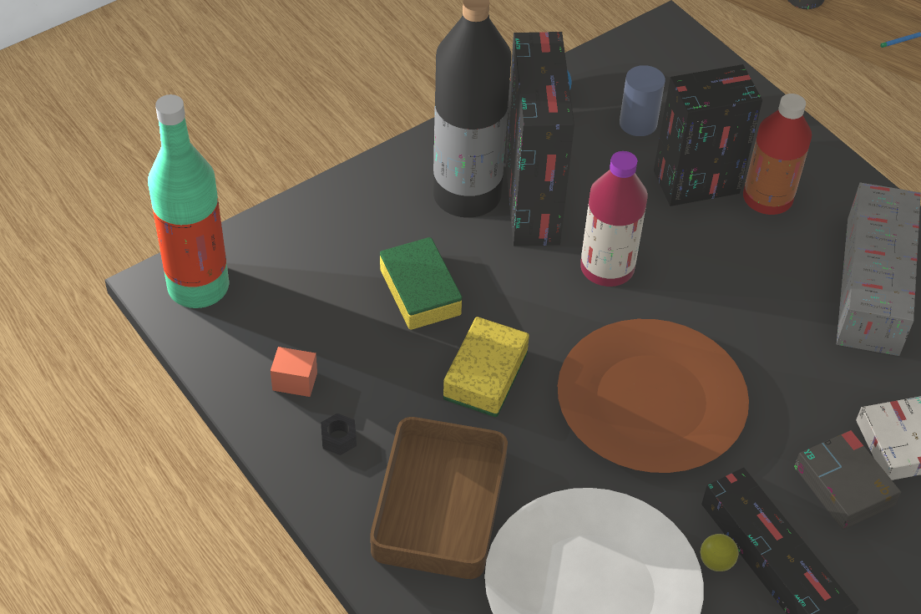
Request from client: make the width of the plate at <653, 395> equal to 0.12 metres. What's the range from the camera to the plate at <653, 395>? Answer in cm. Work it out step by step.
Physical size ≈ 21.7 cm
Edges: (558, 395), (747, 395)
Apparent size = 747 − 558 = 189 px
Focal length ≈ 1590 px
Distance from the camera = focal length × physical size ÷ apparent size = 1590 × 21.7 ÷ 189 = 182.6 cm
